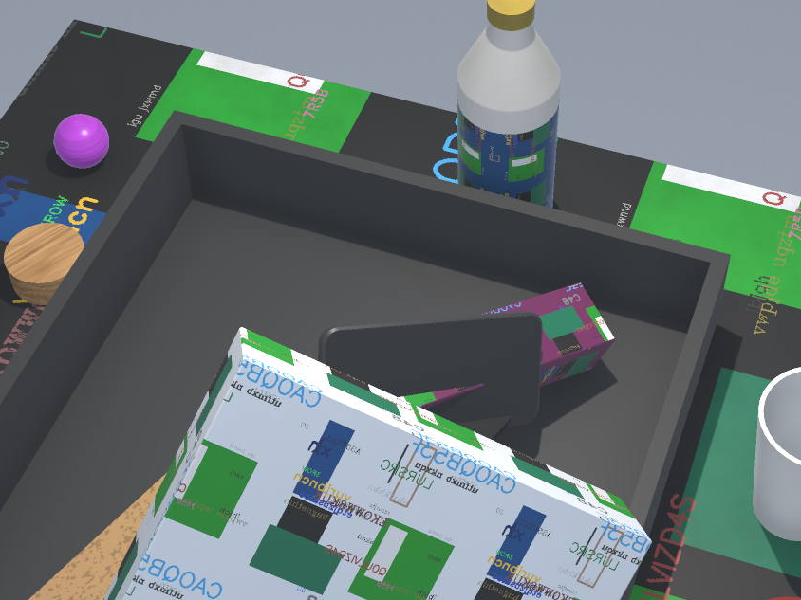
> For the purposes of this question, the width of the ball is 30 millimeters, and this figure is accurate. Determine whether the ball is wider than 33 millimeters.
nope
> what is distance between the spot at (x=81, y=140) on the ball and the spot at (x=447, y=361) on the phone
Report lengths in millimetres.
284
